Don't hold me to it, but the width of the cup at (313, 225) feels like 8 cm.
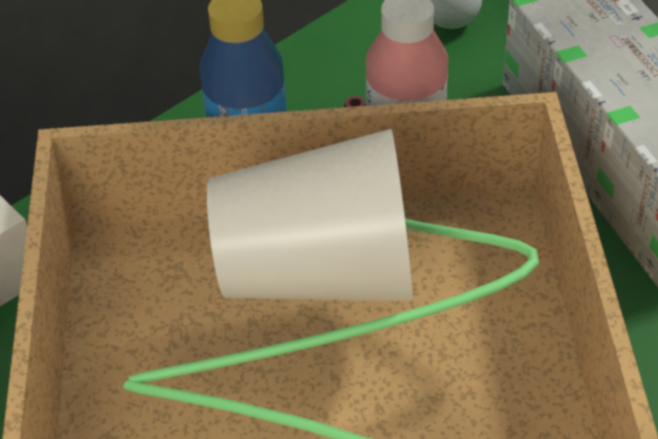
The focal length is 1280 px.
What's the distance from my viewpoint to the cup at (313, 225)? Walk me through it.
Physical span ≈ 9.6 cm
Opposite edges: (211, 238), (404, 214)
Span in the image = √((404 − 211)² + (238 − 214)²) = 194 px
Depth = focal length × physical span / span in the image = 1280 × 9.6 / 194 = 63.3 cm
